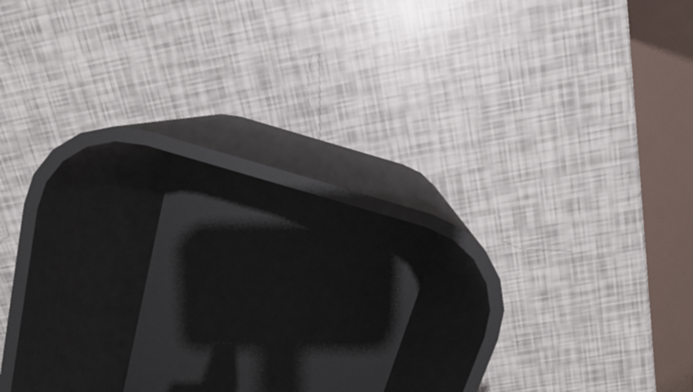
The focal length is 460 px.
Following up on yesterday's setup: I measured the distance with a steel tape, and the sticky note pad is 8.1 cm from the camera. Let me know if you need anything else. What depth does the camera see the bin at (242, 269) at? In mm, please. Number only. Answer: 198
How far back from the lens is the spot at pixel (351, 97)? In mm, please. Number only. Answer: 184
